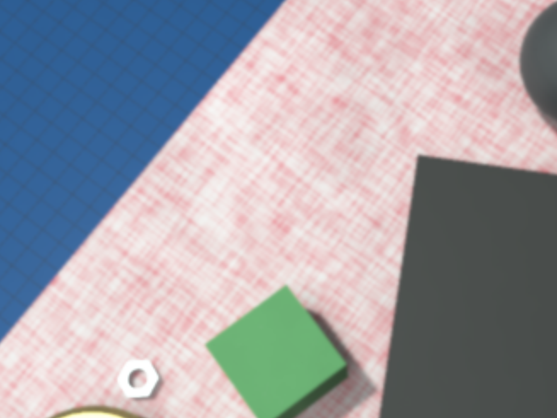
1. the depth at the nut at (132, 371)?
51.3 cm.
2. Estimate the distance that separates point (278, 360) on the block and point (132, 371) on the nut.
8.4 cm.
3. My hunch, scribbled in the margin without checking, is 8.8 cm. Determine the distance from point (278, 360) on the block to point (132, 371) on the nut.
8.4 cm.
